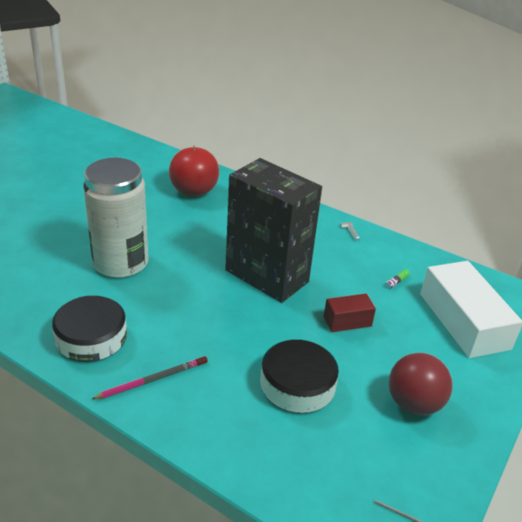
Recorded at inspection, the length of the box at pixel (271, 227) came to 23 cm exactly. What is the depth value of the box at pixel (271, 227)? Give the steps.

Real size ≈ 23.0 cm (given)
Opposite edges: (260, 290), (277, 166)
Apparent size = √((277 - 260)² + (290 - 166)²) = 125 px
Focal length ≈ 660 px
Depth = focal length · real size / apparent size = 660 · 23.0 / 125 = 121.4 cm
